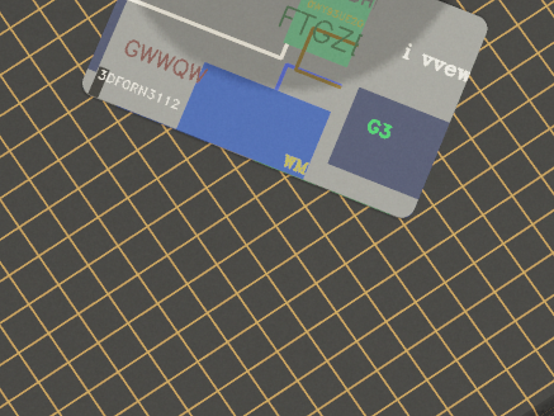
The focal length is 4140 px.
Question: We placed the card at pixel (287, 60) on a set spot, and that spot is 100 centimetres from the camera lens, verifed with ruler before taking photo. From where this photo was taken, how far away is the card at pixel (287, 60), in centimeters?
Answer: 100

